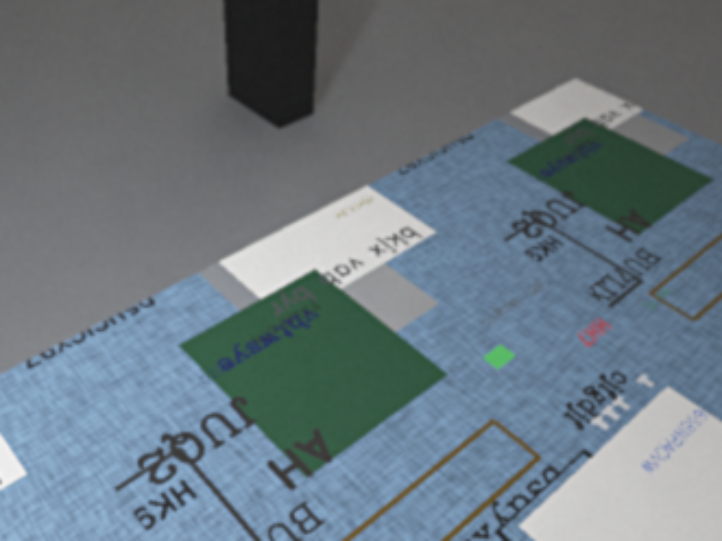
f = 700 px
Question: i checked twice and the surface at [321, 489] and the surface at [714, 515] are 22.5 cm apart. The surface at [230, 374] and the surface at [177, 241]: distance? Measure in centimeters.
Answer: 124.6 cm

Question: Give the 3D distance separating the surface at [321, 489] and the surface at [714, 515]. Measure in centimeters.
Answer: 22.5 cm

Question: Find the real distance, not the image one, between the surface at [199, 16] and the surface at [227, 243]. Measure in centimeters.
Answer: 126 cm

